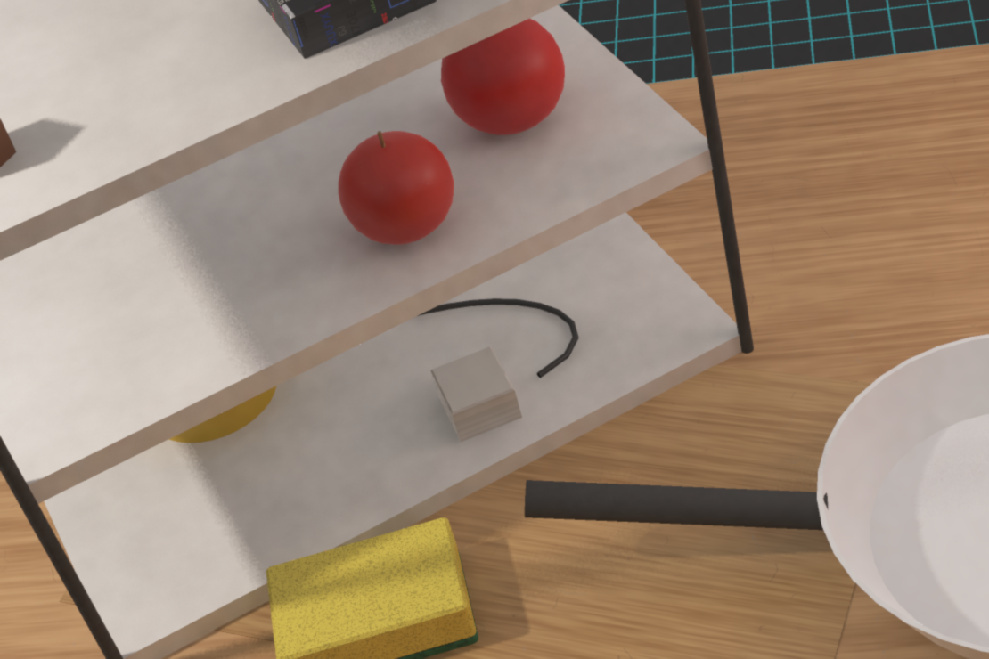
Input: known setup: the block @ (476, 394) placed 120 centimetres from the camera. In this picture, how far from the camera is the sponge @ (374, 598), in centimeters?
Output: 109.9 centimetres
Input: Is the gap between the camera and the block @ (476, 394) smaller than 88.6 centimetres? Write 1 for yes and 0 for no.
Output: 0
